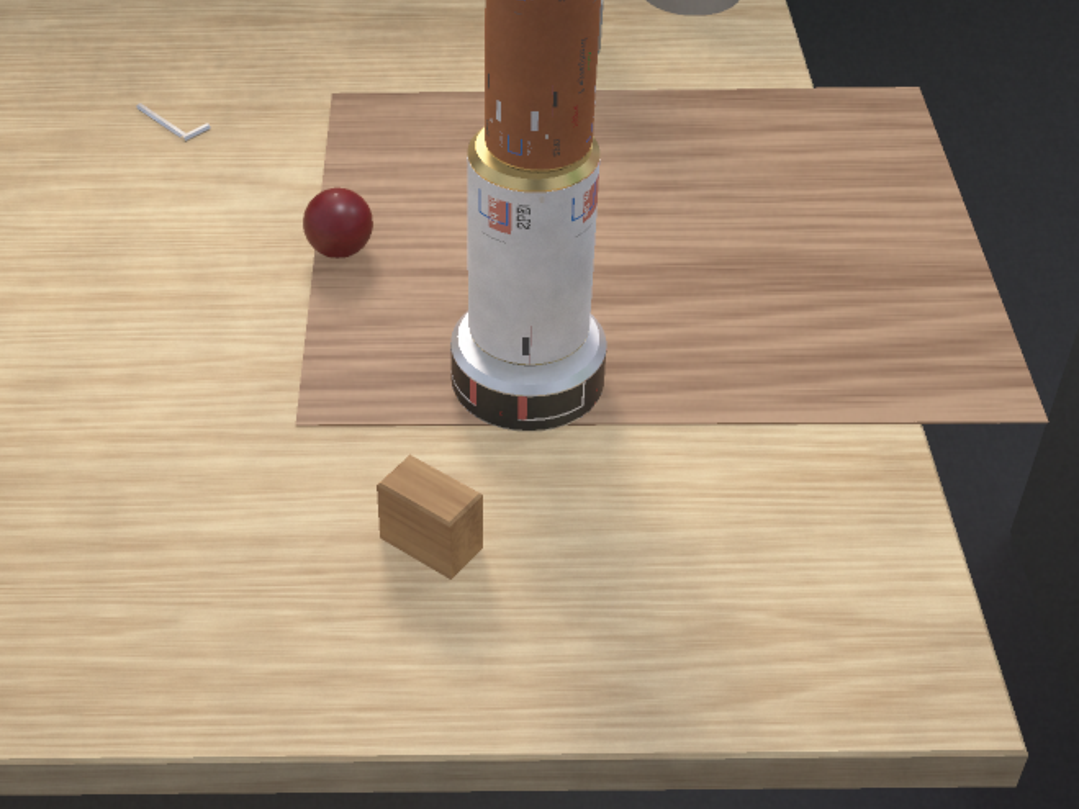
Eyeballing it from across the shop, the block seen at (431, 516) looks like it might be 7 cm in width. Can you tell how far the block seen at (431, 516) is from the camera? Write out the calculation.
True size: about 6.0 cm
Opposite edges: (377, 485), (482, 546)
Apparent size = sqrt((482 - 377)^2 + (546 - 485)^2) = 121 px
Focal length: about 1600 px
Distance = focal length * true size / apparent size = 1600 * 6.0 / 121 = 79.3 cm
